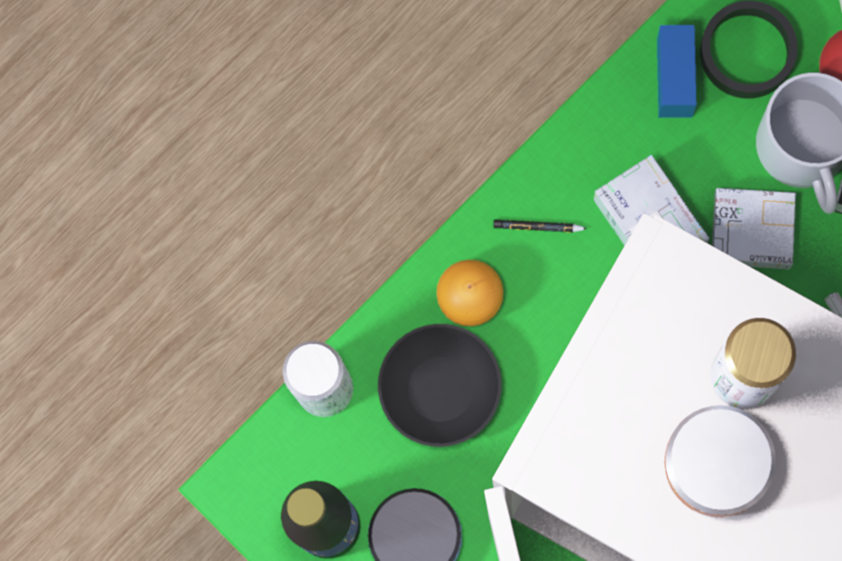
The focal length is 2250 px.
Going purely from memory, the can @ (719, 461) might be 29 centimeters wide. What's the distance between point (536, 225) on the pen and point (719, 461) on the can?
45 centimeters.
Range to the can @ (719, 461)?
173 centimeters.
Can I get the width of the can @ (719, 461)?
8 centimeters.
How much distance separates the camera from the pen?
213 centimeters.
